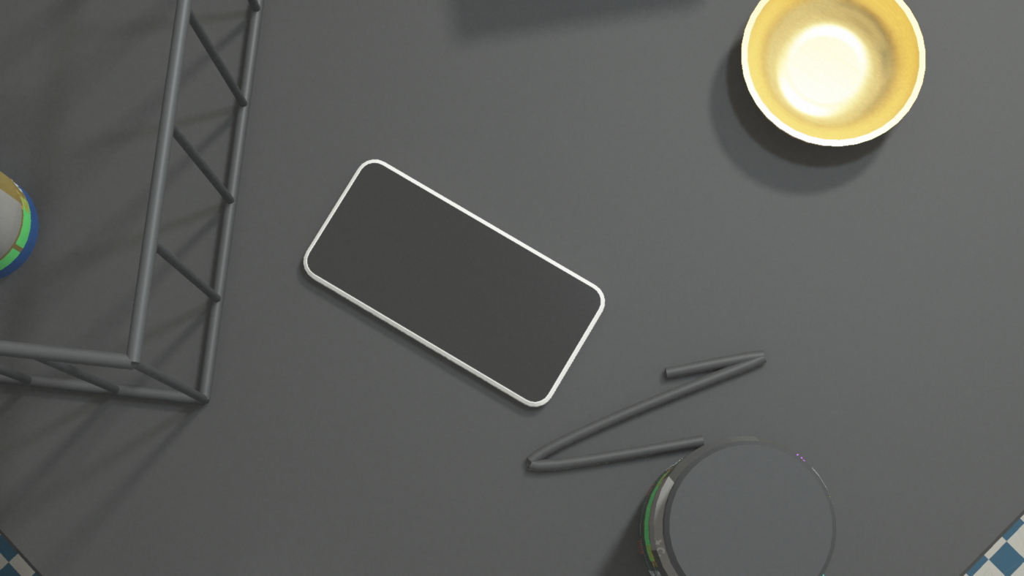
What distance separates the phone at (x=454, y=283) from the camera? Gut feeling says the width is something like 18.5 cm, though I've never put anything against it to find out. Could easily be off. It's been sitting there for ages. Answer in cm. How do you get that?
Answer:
Physical size ≈ 7.1 cm
Edges: (419, 341), (489, 223)
Size in pixels = sqrt((489 - 419)^2 + (341 - 223)^2) = 137 px
Focal length ≈ 1750 px
Depth = focal length * physical size / size in pixels = 1750 * 7.1 / 137 = 90.7 cm
